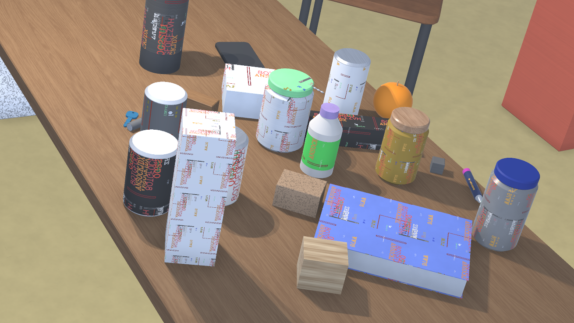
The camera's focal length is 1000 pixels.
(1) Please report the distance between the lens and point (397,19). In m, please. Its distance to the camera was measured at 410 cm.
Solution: 4.1 metres, as you mentioned.
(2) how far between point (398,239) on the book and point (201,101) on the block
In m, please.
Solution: 0.45 metres
